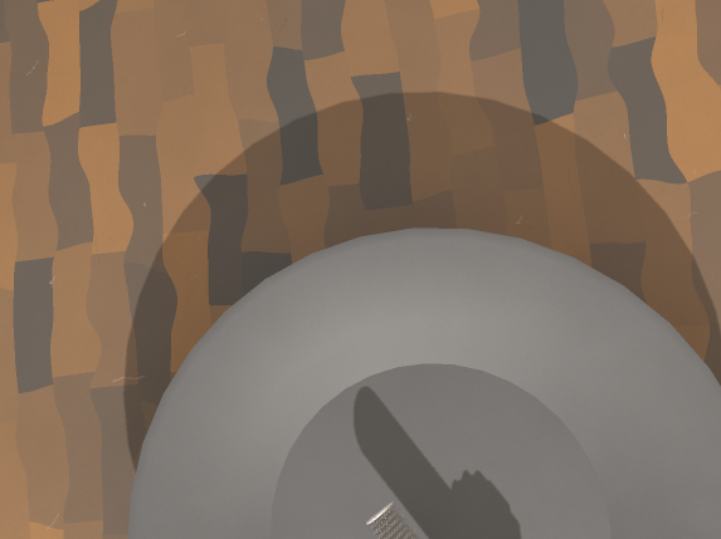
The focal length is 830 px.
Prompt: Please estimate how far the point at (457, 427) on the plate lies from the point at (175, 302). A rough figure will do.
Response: 10 centimetres

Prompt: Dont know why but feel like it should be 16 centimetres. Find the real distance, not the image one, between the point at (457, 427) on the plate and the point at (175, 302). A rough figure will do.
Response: 10 centimetres

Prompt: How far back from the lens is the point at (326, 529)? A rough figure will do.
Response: 24 centimetres

